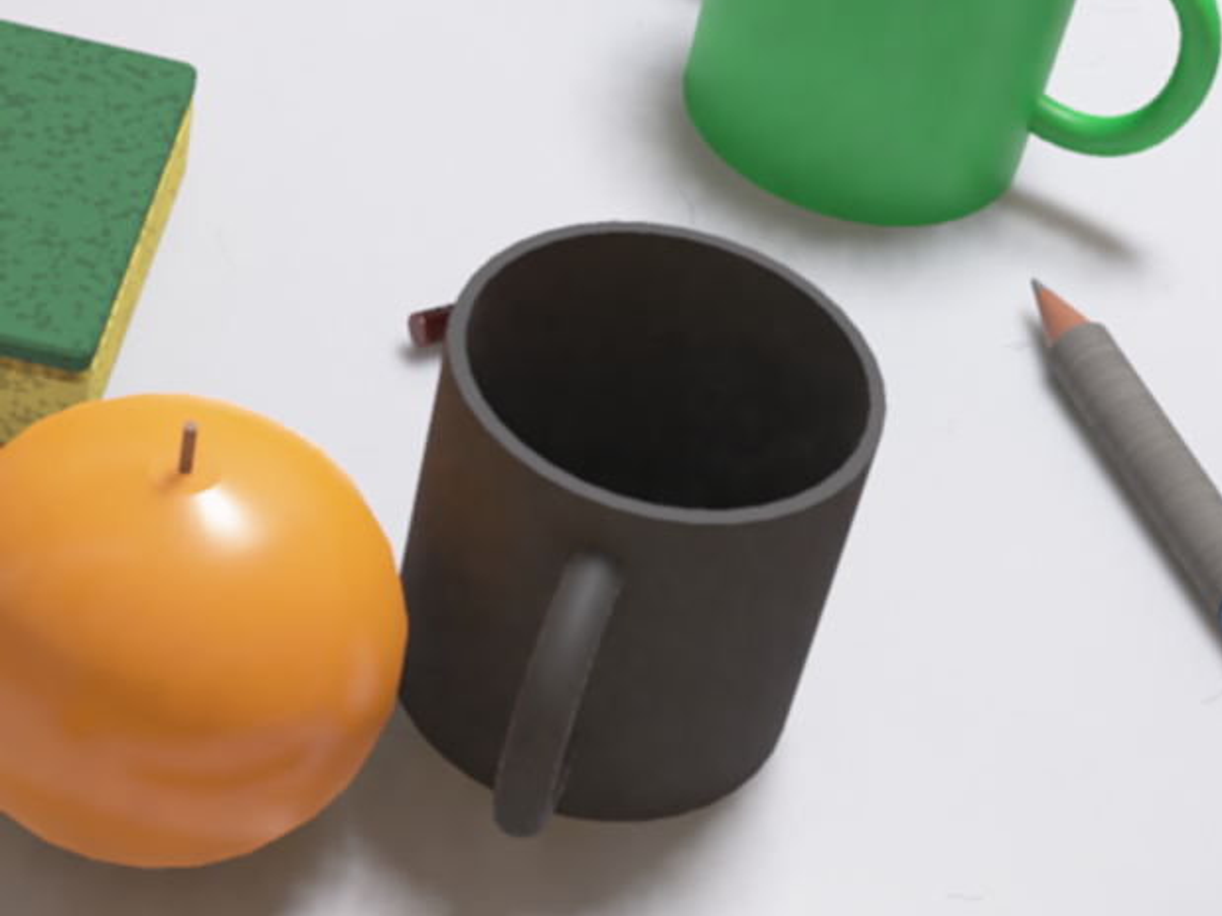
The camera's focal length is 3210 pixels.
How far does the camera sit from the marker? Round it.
0.69 m

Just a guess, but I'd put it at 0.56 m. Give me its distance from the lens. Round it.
0.69 m

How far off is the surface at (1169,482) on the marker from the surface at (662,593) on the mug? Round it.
0.17 m

